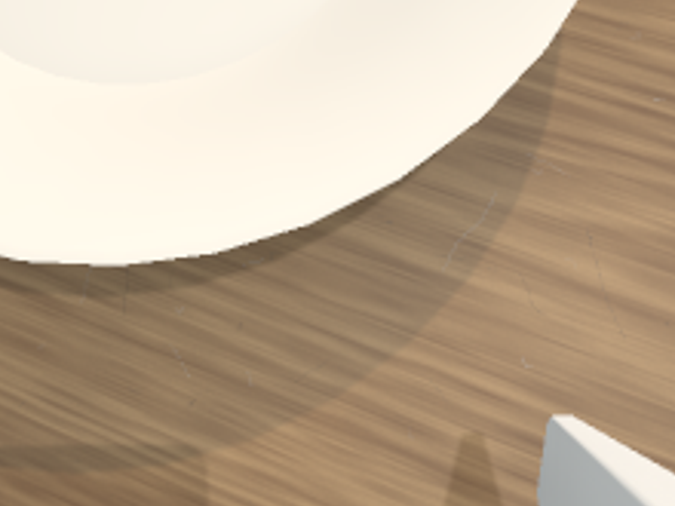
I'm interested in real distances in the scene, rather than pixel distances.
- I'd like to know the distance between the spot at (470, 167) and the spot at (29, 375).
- ~10.1 cm
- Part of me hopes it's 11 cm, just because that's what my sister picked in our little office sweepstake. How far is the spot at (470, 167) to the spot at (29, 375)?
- ~10.1 cm
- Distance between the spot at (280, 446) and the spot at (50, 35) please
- ~10.2 cm
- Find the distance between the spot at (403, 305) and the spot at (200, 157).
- ~5 cm
